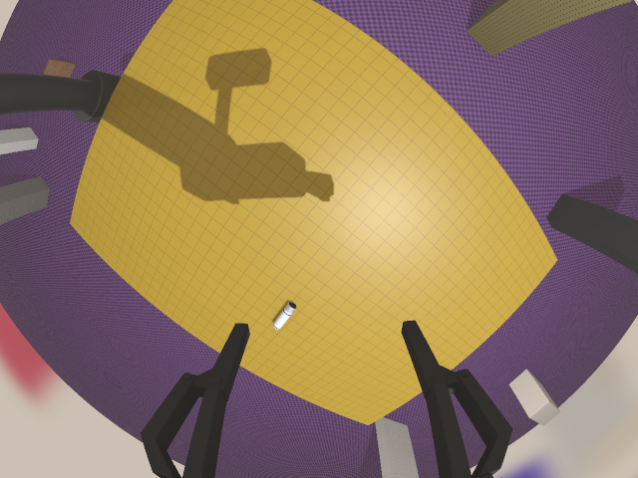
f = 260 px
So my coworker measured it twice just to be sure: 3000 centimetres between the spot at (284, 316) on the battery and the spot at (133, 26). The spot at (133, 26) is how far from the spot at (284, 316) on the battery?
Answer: Roughly 181.2 centimetres. The 3000 centimetres figure must have the wrong number or unit.
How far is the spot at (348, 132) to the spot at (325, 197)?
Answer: 8.7 centimetres.
